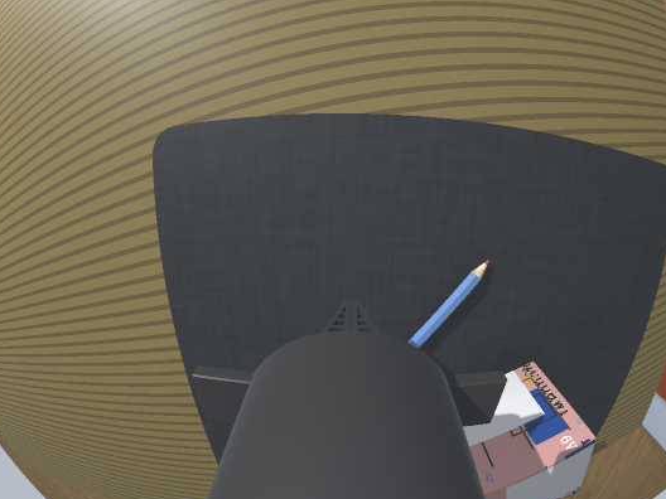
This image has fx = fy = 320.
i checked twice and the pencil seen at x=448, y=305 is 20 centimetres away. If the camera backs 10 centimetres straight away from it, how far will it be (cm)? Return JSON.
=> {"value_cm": 30}
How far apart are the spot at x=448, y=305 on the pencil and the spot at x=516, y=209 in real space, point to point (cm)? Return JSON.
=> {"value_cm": 8.1}
